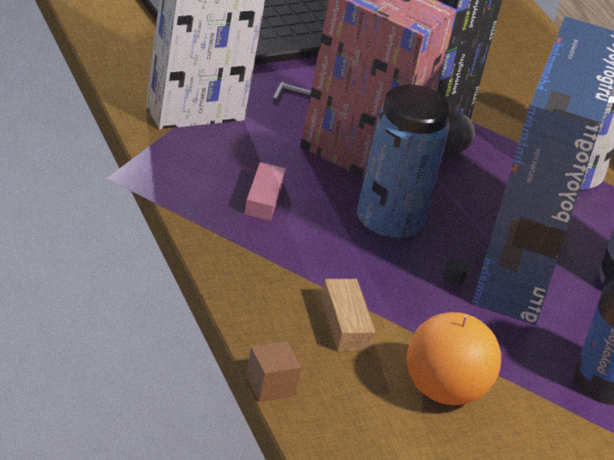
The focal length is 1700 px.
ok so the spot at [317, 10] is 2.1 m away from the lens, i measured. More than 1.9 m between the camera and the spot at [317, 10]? Yes.
